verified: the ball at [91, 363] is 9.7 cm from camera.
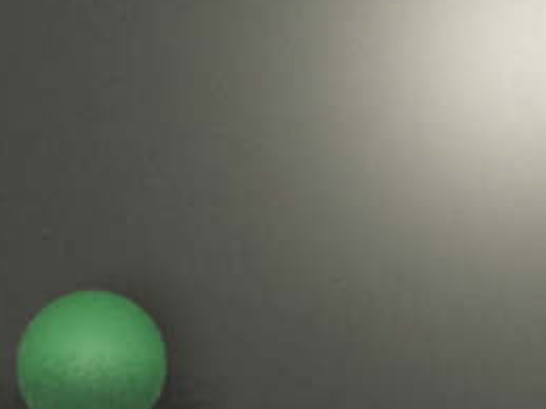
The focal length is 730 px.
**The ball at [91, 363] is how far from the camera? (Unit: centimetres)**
9.7 cm

